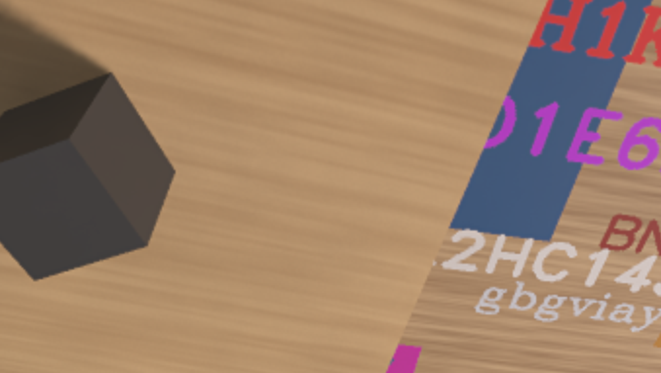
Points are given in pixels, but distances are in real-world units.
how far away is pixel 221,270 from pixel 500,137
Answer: 0.088 m
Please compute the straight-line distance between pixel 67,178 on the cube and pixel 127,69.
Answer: 0.033 m
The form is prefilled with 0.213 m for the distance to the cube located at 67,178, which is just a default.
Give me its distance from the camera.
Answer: 0.151 m
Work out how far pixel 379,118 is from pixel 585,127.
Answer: 0.052 m
